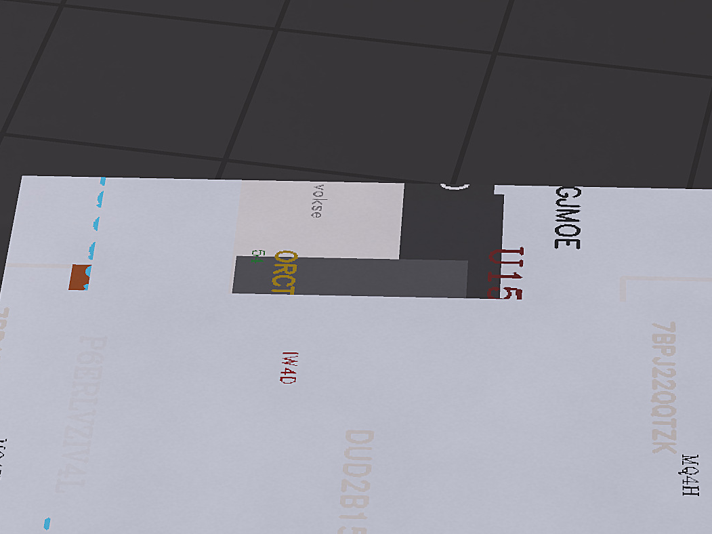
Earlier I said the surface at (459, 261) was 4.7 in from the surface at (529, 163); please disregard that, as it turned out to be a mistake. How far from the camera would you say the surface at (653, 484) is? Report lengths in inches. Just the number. 34.1
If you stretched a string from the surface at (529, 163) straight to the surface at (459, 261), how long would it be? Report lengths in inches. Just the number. 2.2
